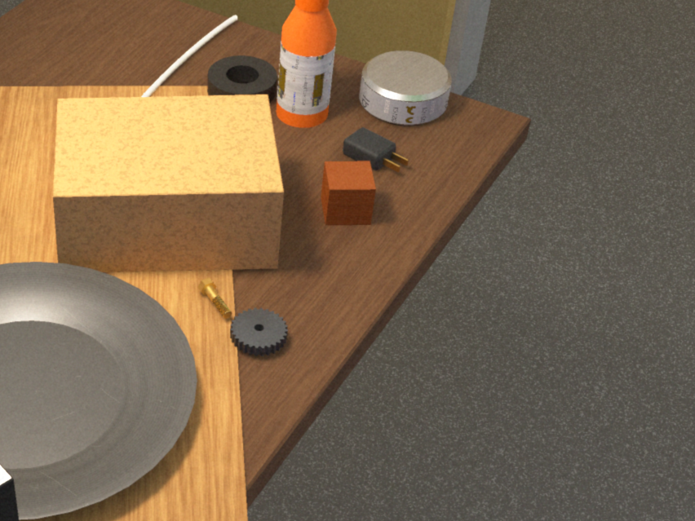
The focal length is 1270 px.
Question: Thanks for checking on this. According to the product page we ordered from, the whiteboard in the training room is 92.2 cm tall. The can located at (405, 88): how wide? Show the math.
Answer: Distance ~ 119.7 cm
Endpoints: (360, 82), (449, 93)
Apparent span = sqrt((449 - 360)**2 + (93 - 82)**2) = 90 px
Real span = distance * apparent span / focal length = 119.7 * 90 / 1270 = 8.5 cm
